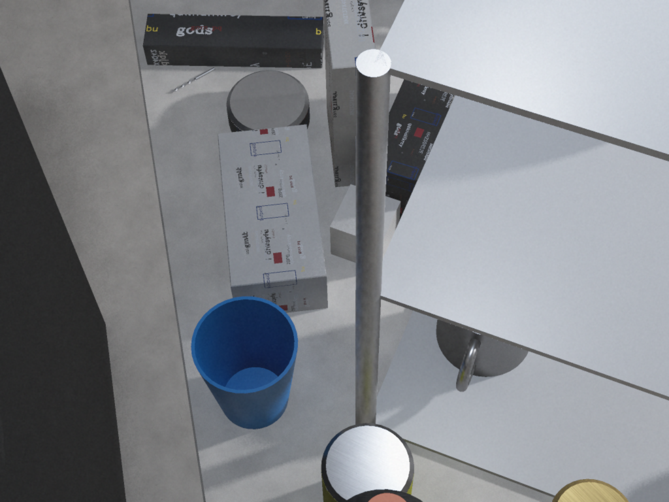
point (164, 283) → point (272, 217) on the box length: 114.5cm
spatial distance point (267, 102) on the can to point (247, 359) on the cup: 28.1cm
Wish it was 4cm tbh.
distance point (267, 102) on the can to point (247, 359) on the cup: 28.1cm
